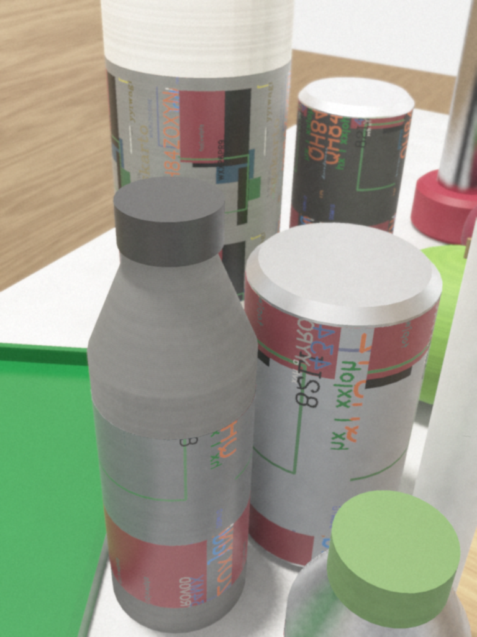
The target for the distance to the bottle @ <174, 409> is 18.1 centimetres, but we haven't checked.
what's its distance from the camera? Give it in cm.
20.1
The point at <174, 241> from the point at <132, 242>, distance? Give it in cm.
1.2
